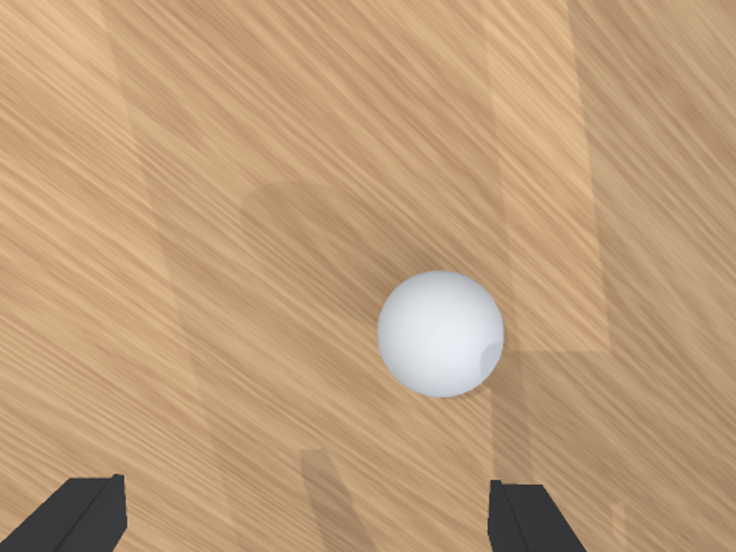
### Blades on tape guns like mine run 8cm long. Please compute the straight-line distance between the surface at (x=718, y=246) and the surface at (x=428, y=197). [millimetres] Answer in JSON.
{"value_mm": 103}

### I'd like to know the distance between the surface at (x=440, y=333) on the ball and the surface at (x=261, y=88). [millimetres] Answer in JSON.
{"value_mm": 93}

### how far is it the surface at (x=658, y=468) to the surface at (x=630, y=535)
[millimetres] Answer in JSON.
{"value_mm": 36}

